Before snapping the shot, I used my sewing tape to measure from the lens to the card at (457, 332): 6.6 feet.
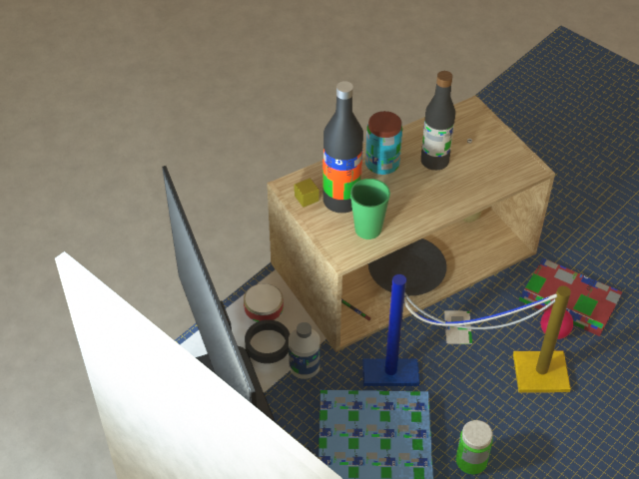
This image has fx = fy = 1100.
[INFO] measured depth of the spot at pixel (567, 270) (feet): 6.9
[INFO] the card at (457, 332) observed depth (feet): 6.6
